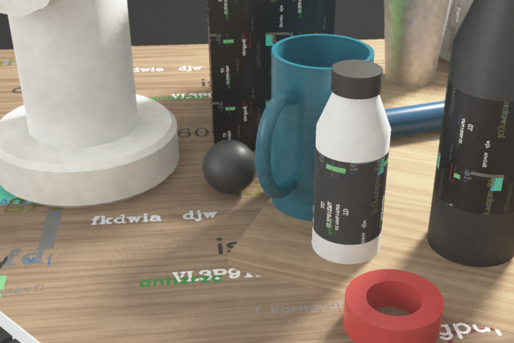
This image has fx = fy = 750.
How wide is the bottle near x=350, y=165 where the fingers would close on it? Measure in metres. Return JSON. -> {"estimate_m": 0.045}
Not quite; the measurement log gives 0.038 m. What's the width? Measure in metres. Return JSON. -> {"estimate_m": 0.038}
